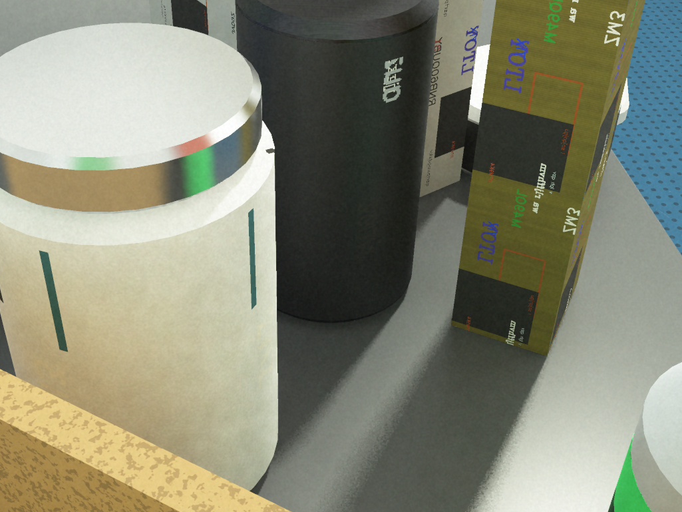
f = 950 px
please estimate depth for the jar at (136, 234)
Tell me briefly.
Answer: Around 21.4 centimeters.
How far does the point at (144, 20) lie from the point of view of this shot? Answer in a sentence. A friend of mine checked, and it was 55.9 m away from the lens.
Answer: Roughly 55.9 centimeters. The 55.9 m figure must have the wrong number or unit.
